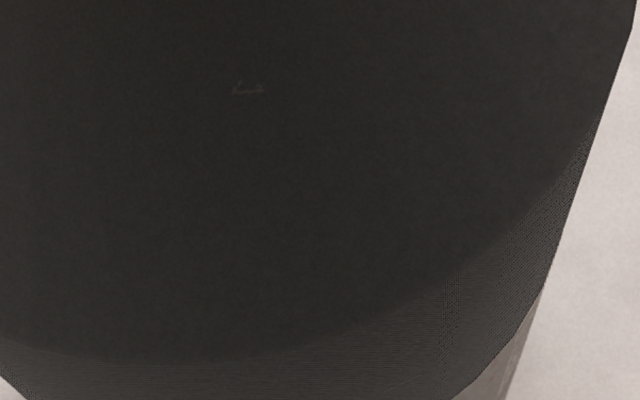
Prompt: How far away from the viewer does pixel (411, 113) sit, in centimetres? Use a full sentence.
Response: Measured from the camera, pixel (411, 113) is 15.4 centimetres away.

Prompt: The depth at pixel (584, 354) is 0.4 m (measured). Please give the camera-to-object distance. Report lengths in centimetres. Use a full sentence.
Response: The depth of pixel (584, 354) is 40 centimetres.

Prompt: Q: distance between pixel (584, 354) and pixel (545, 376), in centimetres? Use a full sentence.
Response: The segment joining pixel (584, 354) and pixel (545, 376) has a length of 0.9 centimetres.

